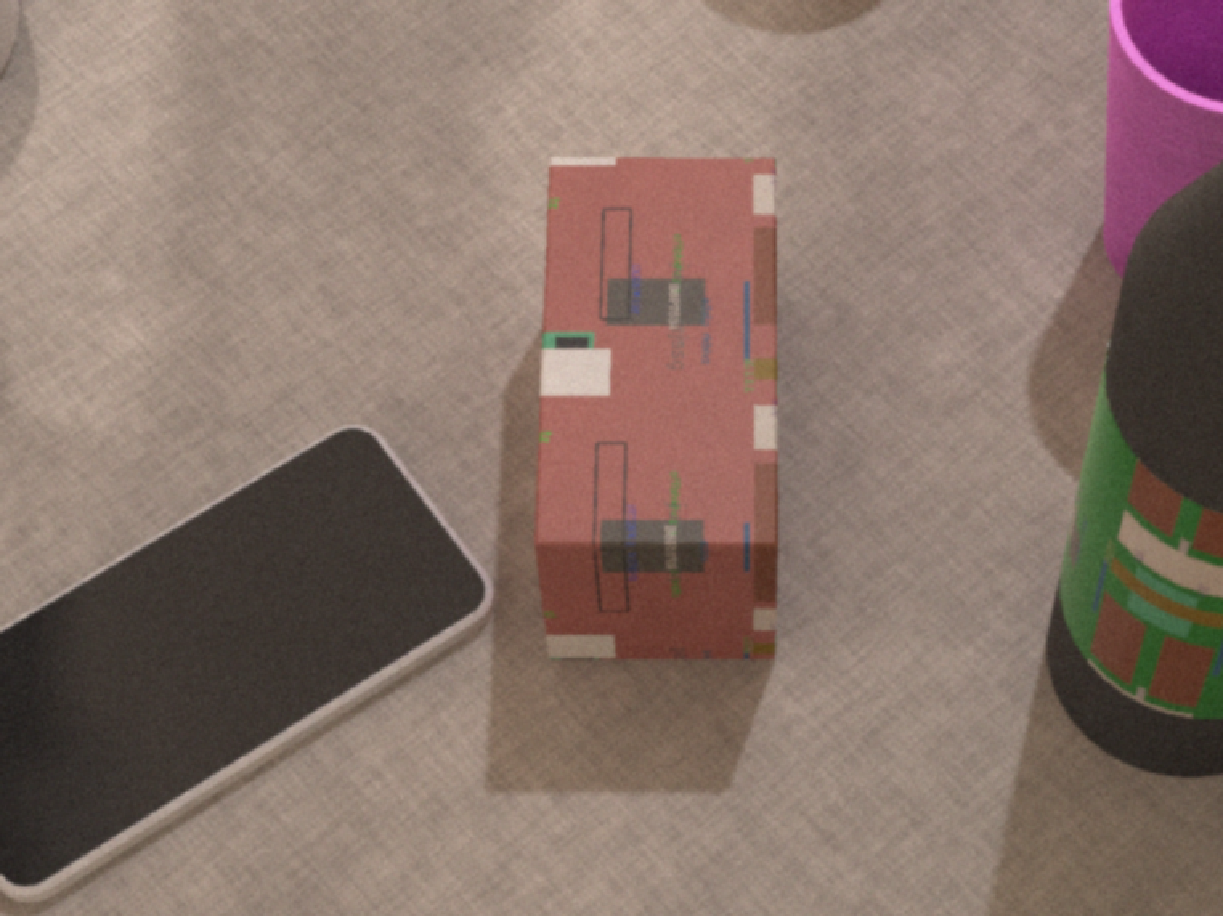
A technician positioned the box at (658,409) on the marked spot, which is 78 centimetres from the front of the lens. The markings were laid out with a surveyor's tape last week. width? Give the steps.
Distance: about 78.0 cm (as stated)
Edges: (540, 408), (776, 408)
Apparent size = 776 - 540 = 236 px
Focal length: about 2900 px
True size = distance * apparent size / focal length = 78.0 * 236 / 2900 = 6.3 cm
